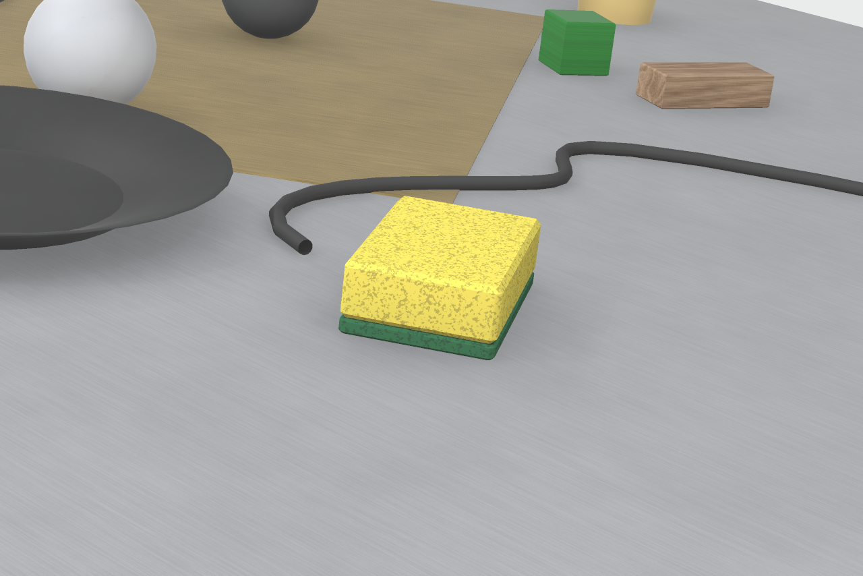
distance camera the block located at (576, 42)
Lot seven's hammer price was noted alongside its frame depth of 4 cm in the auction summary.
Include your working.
Actual size ~ 4.2 cm
Edges: (541, 38), (612, 47)
Size in the image = sqrt((612 - 541)**2 + (47 - 38)**2) = 72 px
Focal length ~ 1920 px
Distance = focal length * actual size / size in the image = 1920 * 4.2 / 72 = 112.0 cm
